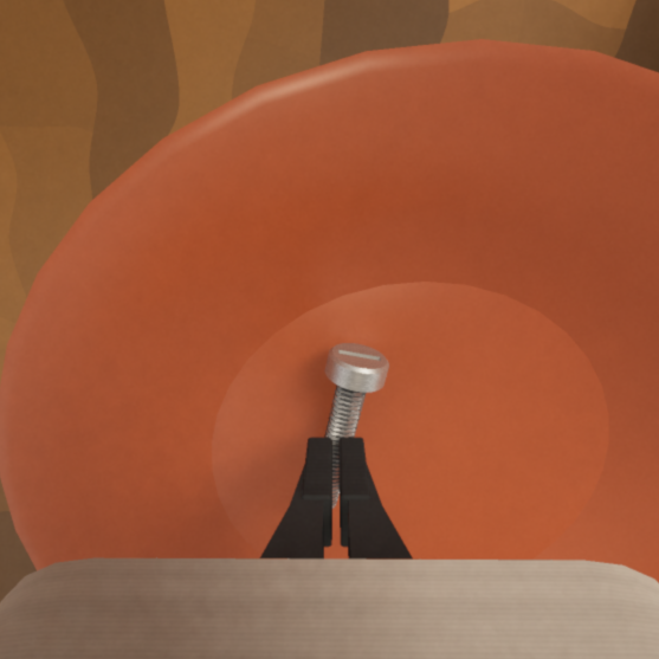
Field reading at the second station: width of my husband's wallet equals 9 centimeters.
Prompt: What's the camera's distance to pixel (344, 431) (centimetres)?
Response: 10.2

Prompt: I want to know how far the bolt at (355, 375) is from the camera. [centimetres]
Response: 9.1

